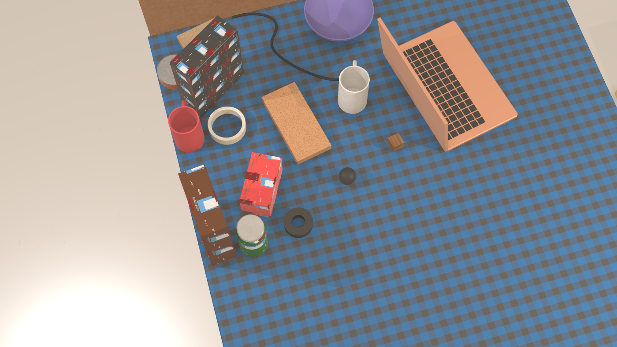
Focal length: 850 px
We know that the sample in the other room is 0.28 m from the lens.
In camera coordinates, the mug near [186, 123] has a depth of 2.07 m.
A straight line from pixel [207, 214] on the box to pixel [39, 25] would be 1.81 m long.
